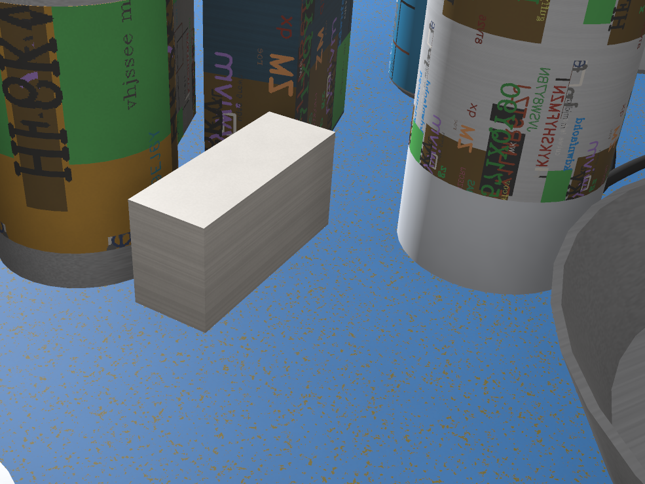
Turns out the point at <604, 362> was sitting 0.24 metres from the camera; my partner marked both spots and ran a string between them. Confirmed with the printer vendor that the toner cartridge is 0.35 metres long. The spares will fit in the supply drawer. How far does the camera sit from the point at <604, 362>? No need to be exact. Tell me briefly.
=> Measured from the camera, the point at <604, 362> is 0.24 metres away.
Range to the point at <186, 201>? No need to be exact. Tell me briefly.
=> The depth of the point at <186, 201> is 0.25 metres.
